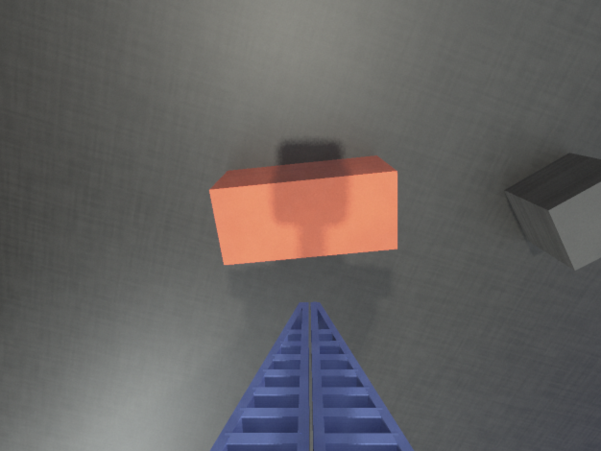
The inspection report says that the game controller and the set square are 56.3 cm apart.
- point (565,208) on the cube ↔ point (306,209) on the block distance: 14.7 cm
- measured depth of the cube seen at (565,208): 19.9 cm
